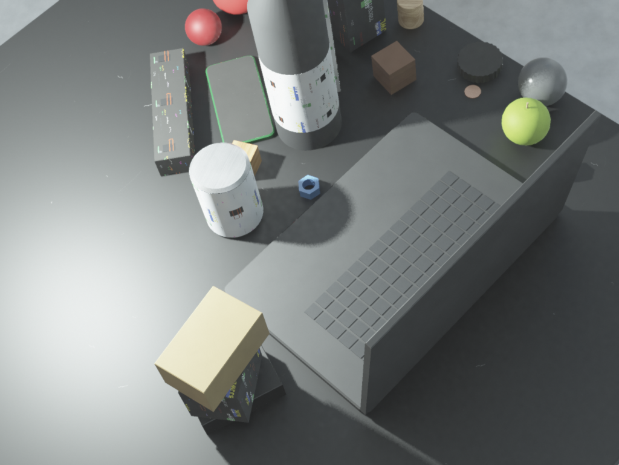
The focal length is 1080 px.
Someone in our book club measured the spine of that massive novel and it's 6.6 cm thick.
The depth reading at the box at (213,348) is 112.4 cm.
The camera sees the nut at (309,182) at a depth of 139.2 cm.
